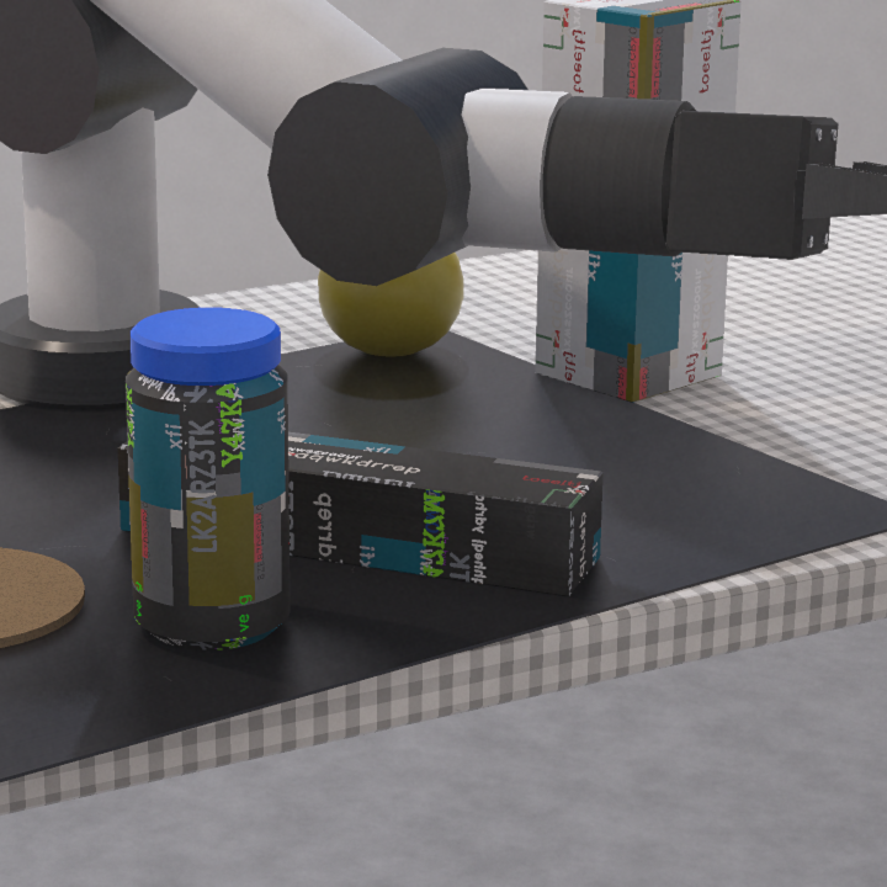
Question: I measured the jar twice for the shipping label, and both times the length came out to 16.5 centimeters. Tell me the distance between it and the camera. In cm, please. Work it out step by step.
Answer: Actual span = 16.5 cm, as given
Endpoints: (206, 308), (209, 649)
Span in pixels = sqrt((209 - 206)^2 + (649 - 308)^2) = 341 px
Focal length ≈ 2370 px
Depth = focal length * actual span / span in pixels = 2370 * 16.5 / 341 = 114.7 cm
